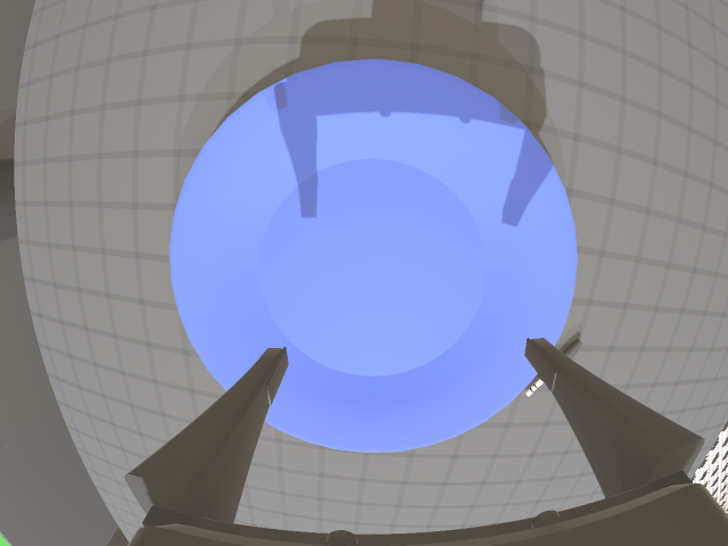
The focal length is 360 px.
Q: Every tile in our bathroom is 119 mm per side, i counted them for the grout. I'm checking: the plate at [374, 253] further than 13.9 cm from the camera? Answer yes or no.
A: yes
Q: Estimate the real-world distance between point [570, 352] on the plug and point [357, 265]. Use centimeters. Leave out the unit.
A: 14
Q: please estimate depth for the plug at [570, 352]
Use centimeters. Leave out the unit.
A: 19.2
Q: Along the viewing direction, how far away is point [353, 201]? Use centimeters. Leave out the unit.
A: 17.6
